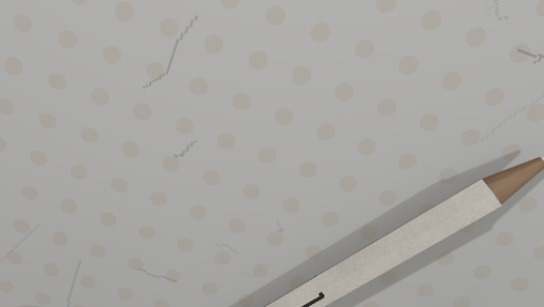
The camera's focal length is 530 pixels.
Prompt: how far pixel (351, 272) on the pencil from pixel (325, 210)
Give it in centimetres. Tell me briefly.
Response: ~1.6 centimeters

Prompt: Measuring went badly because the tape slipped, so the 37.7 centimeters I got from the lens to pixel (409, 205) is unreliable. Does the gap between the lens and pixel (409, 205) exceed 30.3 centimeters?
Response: No.

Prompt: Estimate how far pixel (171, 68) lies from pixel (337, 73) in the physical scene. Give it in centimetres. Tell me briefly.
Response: That's roughly 3.6 centimeters.

